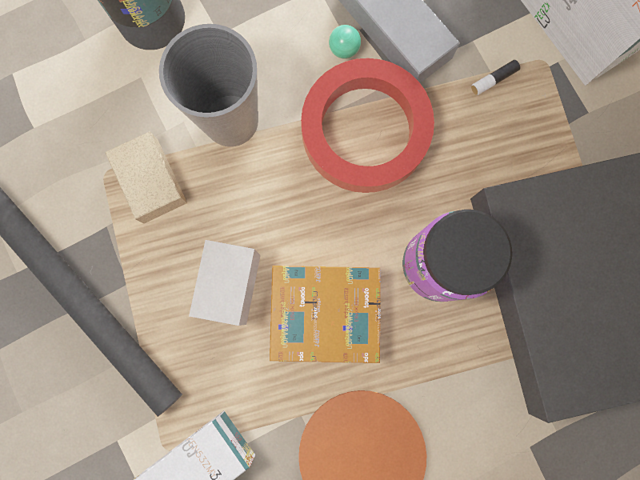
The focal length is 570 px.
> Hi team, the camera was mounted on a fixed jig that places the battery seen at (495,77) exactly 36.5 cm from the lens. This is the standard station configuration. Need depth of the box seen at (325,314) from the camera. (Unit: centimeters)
Depth: 33.2 cm.
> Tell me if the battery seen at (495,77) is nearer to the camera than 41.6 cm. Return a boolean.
True
